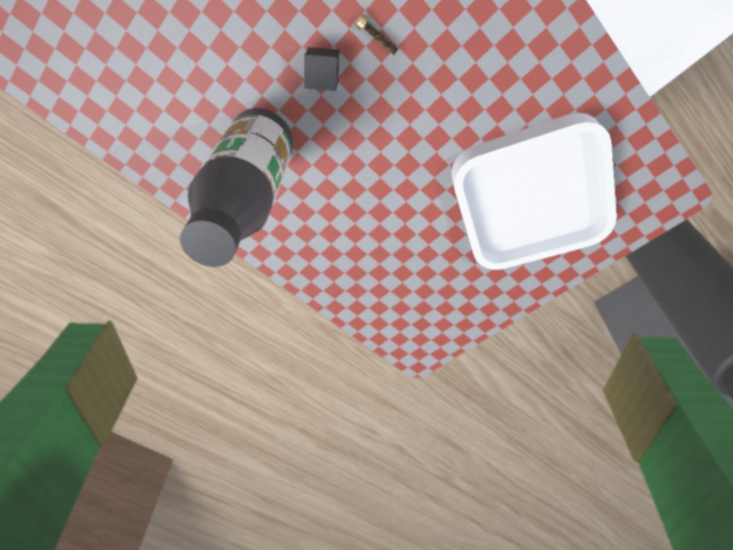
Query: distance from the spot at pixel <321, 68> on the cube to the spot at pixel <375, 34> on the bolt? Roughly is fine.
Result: Around 0.04 m
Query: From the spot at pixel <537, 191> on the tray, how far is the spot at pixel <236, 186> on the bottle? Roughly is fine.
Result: Around 0.24 m
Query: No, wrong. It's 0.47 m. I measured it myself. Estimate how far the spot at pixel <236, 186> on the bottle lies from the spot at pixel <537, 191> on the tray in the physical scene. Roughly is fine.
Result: 0.47 m
